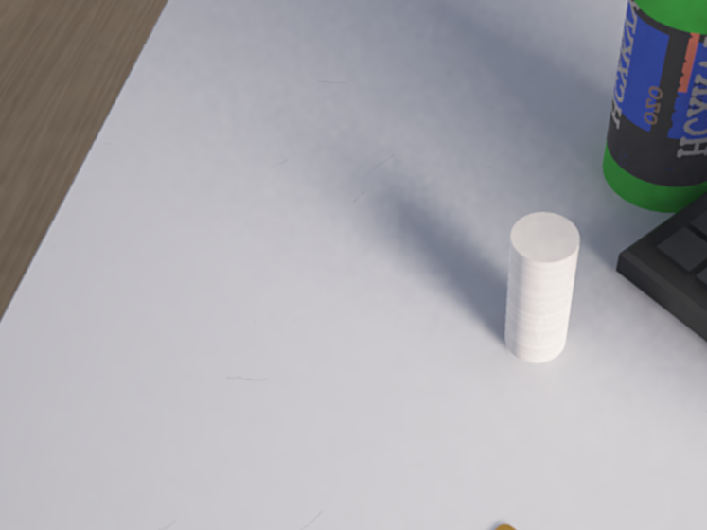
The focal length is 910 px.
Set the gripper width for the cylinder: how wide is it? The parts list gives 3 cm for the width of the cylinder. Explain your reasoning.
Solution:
Physical size ≈ 3.0 cm (given)
Answer: 3.0 cm
